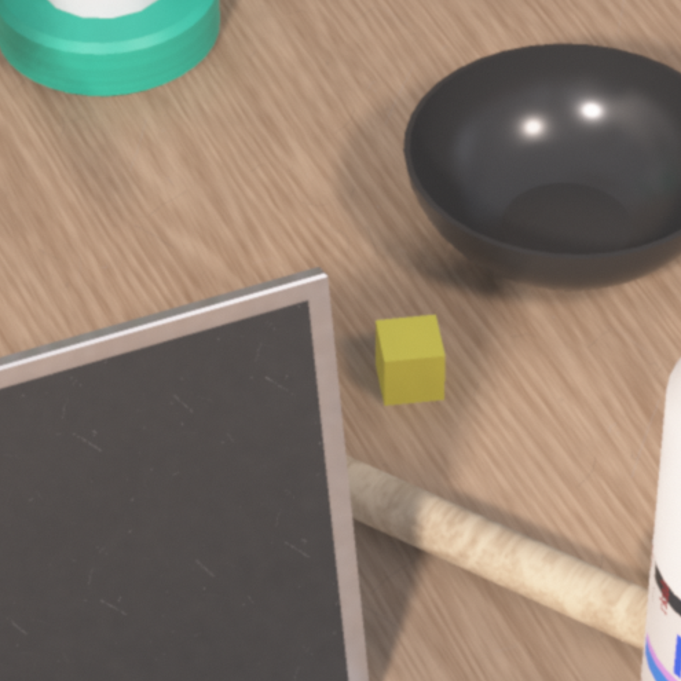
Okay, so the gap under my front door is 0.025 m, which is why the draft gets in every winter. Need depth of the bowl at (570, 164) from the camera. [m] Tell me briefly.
1.64 m, roughly.
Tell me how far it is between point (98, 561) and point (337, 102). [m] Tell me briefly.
approx 0.45 m
